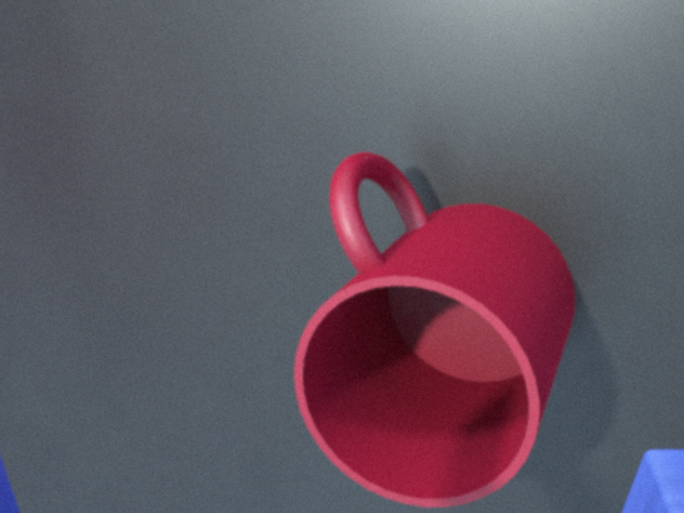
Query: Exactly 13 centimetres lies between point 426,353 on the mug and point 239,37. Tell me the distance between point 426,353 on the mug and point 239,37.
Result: 13 centimetres.
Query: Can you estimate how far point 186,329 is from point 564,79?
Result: 17.6 centimetres.
